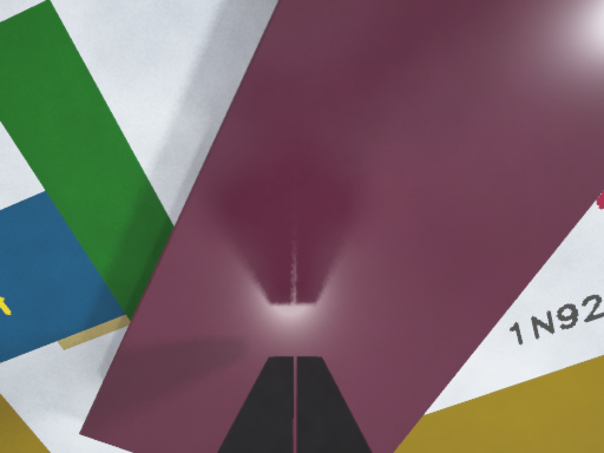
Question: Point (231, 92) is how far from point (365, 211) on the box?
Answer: I get 0.057 metres.

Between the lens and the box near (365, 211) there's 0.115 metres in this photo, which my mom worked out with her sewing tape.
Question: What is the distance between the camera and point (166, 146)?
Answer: It's 0.129 metres away.

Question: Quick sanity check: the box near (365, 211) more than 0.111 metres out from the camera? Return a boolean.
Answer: True

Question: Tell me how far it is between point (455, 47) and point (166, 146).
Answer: Straight line: 0.098 metres.

